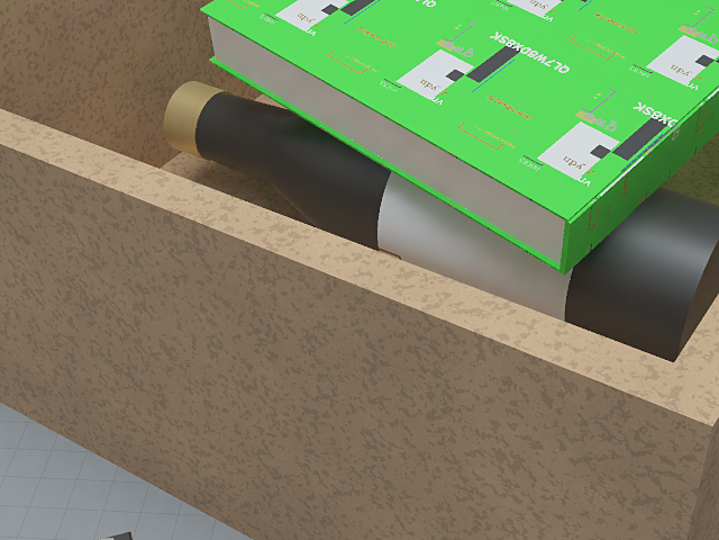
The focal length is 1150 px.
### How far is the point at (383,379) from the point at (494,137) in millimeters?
124

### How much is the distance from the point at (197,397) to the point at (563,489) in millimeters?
116

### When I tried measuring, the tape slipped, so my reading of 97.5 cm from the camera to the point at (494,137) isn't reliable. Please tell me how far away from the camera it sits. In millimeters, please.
372

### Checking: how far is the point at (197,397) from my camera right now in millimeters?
330

